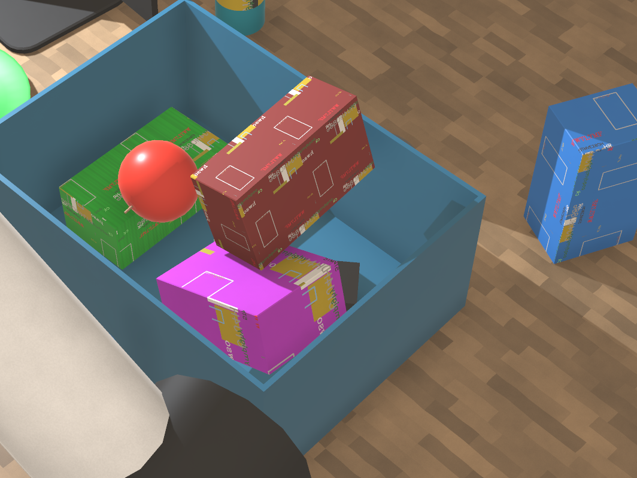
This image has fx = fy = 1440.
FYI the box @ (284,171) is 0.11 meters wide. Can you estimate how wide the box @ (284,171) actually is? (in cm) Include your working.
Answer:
Real size ≈ 11.0 cm (as stated)
Answer: 11.0 cm
